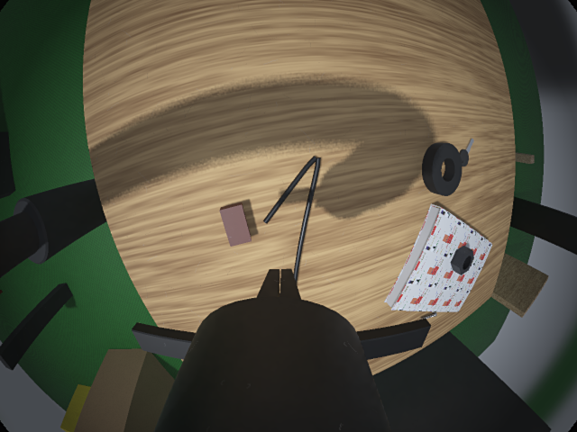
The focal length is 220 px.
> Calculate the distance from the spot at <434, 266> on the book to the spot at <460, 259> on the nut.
5 cm
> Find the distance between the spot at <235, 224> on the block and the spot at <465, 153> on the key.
34 cm
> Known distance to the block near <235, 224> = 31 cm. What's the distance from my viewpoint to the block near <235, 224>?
31 cm
